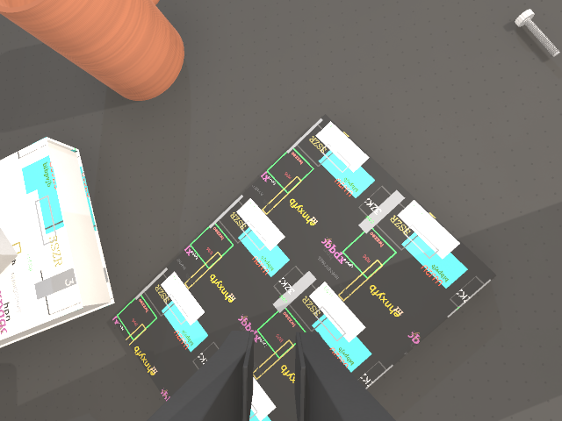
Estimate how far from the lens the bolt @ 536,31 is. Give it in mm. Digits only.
218
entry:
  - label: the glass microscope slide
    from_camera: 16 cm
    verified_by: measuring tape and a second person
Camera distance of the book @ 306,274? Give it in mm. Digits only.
222
